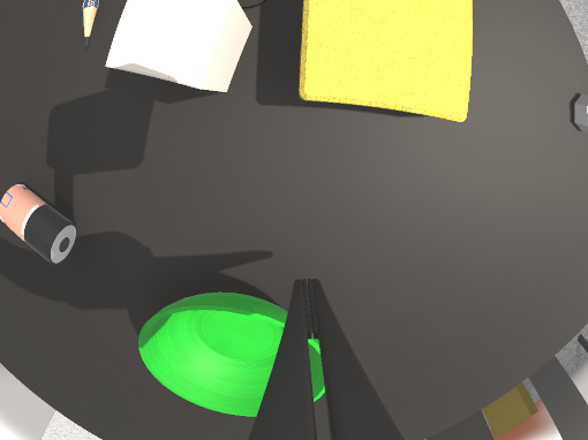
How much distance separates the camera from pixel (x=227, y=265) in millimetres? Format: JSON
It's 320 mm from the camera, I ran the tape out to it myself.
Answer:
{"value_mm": 320}
